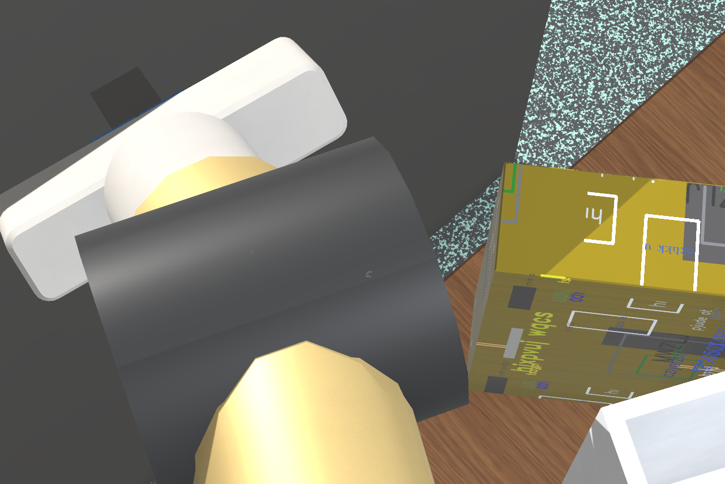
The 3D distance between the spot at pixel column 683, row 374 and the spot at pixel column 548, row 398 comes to 103 millimetres.
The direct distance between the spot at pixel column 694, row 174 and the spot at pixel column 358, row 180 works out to 557 millimetres.
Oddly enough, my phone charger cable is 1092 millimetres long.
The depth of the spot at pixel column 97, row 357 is 1488 millimetres.
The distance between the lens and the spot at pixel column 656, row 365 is 1013 millimetres.
